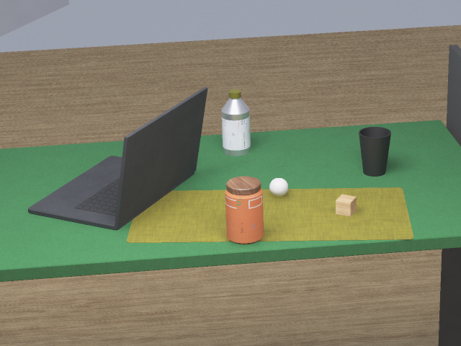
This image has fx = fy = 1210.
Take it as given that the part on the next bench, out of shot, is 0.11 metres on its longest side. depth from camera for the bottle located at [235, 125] ~2.95 metres.
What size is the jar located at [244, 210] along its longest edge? ~0.14 metres.
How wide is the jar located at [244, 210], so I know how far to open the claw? ~0.08 metres.
